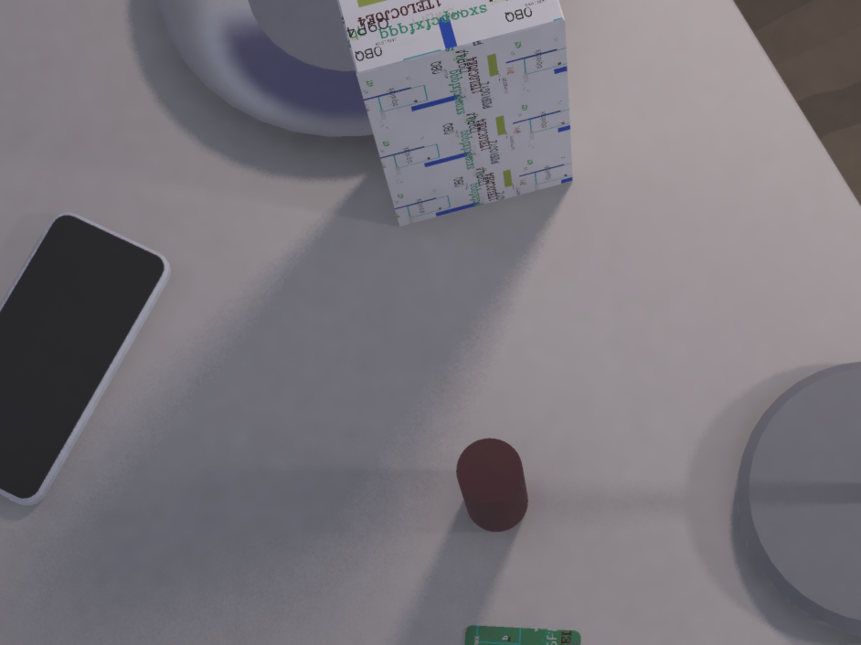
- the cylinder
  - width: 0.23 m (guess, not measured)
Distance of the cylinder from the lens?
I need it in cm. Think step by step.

Real size ~ 2.8 cm
Edges: (462, 494), (523, 476)
Apparent size = sqrt((523 - 462)**2 + (494 - 476)**2) = 64 px
Focal length ~ 1990 px
Depth = focal length * real size / apparent size = 1990 * 2.8 / 64 = 87.1 cm
